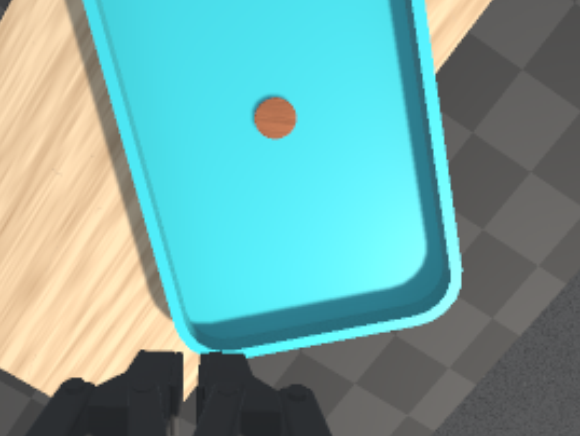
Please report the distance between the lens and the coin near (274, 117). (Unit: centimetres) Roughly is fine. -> 41 centimetres
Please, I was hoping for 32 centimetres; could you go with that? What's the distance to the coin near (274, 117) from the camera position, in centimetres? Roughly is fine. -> 41 centimetres
